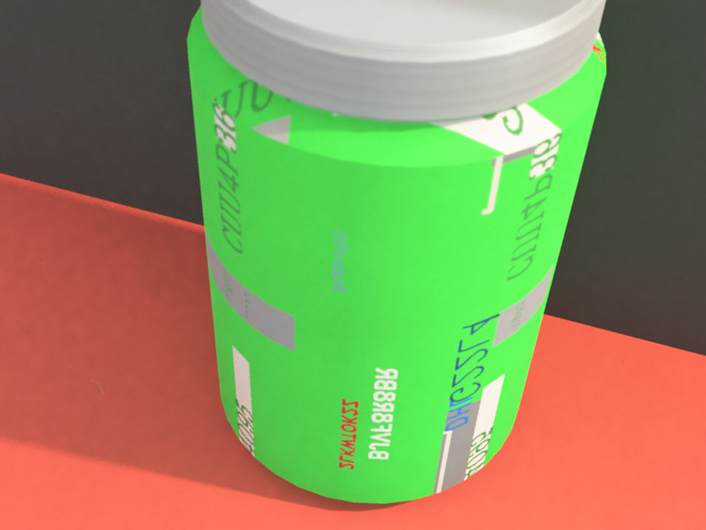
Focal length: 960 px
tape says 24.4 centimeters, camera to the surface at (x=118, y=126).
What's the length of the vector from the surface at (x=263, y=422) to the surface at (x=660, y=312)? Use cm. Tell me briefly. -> Straight line: 10 centimetres.
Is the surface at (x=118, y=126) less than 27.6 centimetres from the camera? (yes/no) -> Yes
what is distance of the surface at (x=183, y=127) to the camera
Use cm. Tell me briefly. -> That's 23.7 centimetres.
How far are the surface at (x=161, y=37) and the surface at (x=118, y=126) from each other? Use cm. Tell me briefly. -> I get 3.3 centimetres.
